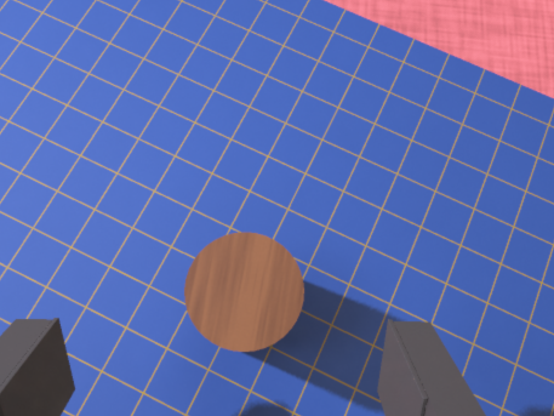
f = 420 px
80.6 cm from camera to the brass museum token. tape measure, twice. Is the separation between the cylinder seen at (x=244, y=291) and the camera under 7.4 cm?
No
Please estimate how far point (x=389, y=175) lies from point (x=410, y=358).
About 9.7 cm
